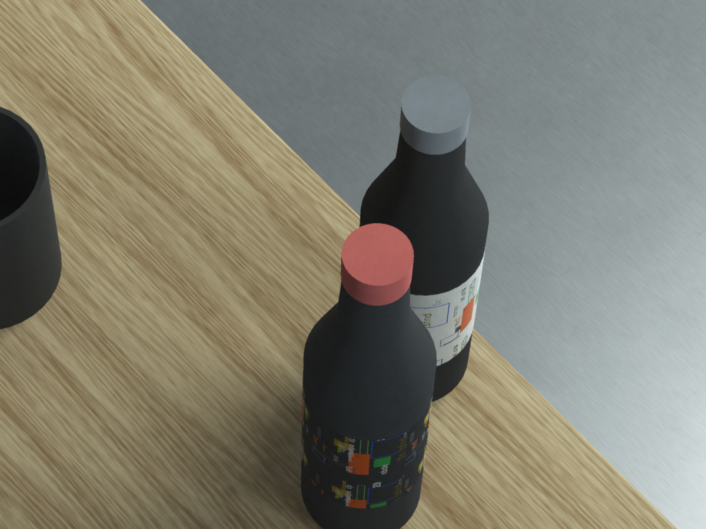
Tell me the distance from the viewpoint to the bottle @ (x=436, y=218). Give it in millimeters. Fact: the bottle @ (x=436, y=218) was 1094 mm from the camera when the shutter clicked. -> 1094 mm.
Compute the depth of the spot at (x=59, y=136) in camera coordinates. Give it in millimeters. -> 1314 mm.
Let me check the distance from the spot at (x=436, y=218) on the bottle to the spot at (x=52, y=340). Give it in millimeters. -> 259 mm.
